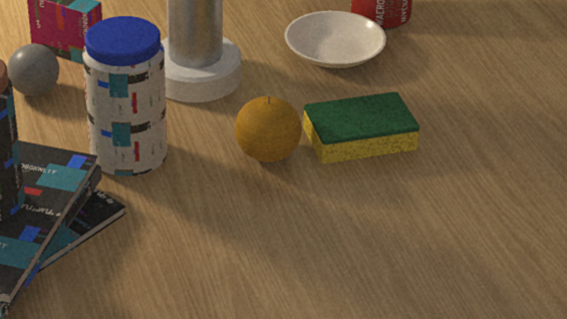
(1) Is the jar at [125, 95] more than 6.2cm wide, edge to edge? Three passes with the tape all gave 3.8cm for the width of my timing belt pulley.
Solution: Yes
